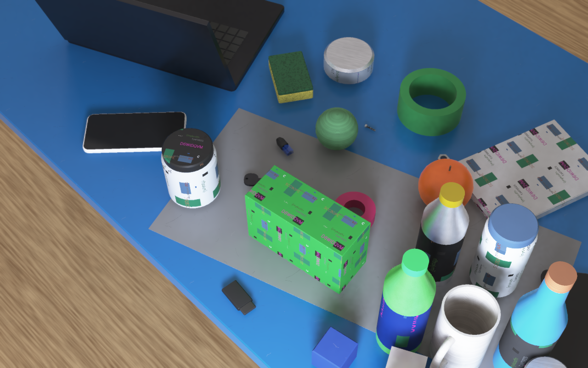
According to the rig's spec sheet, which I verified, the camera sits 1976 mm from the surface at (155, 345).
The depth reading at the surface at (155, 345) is 1976 mm.
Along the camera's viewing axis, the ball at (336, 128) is 1141 mm out.
